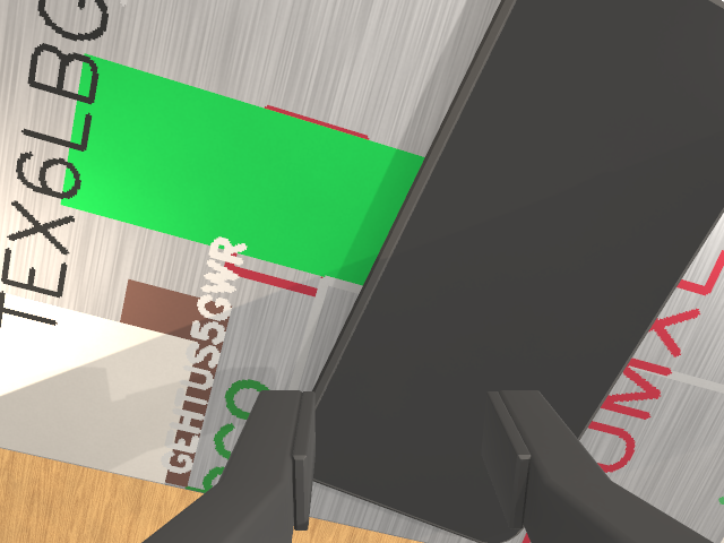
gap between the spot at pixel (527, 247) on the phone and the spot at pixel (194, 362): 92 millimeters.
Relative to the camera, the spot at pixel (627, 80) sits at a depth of 124 millimeters.
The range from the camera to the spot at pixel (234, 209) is 137 millimeters.
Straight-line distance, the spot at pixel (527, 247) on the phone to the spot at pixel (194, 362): 92 millimeters.
